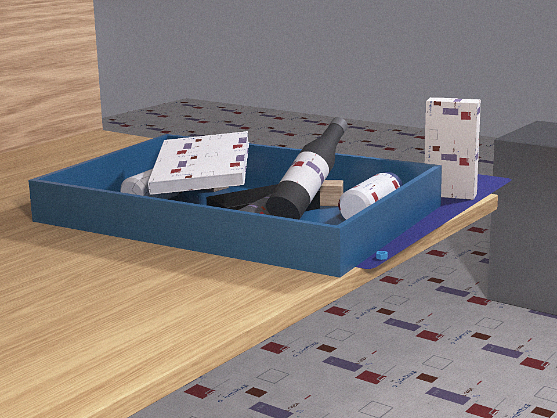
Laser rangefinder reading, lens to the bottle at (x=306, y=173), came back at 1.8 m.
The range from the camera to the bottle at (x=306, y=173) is 1.8 m.
